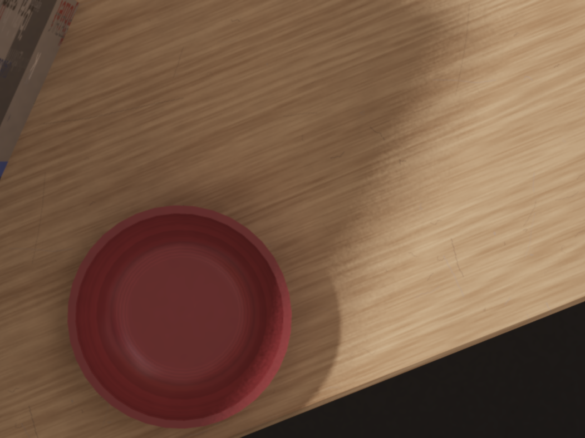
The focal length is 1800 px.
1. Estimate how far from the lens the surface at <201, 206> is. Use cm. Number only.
68.5
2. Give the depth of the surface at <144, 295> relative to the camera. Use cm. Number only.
68.2
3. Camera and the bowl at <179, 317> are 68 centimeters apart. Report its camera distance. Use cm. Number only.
68
